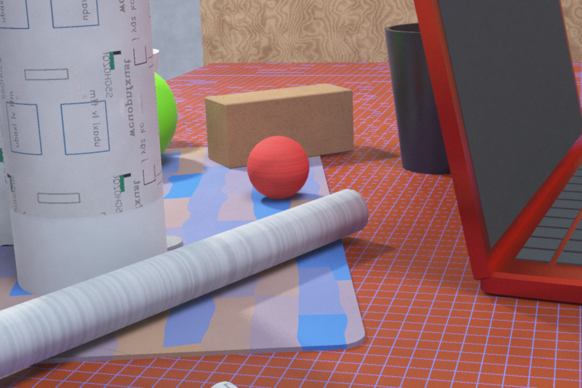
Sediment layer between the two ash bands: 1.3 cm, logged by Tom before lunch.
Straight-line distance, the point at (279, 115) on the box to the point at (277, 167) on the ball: 12.5 cm.
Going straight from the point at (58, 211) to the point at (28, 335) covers 9.2 cm.
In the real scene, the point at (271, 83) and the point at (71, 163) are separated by 69.5 cm, point to point.
